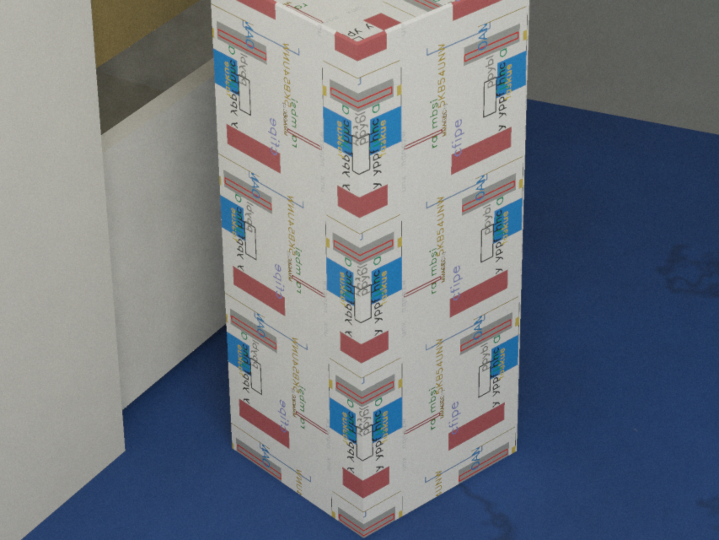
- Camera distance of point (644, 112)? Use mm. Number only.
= 2569
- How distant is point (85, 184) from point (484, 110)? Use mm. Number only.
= 133
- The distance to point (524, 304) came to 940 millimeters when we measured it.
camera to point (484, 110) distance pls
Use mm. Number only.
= 772
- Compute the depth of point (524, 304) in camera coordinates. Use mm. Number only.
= 940
